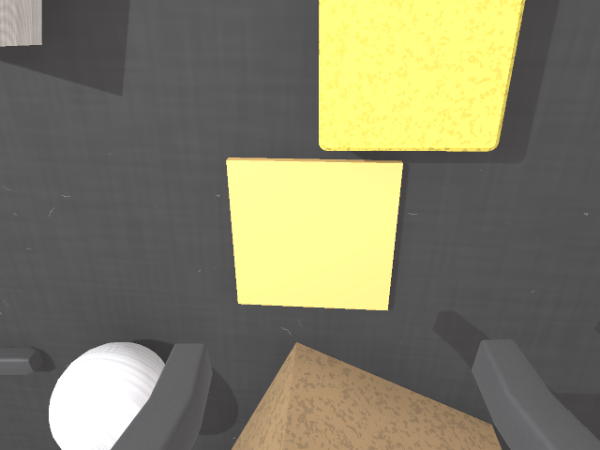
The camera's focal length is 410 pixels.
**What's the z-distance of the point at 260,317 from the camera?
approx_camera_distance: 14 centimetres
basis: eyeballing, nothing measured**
Somewhere near 25 centimetres.

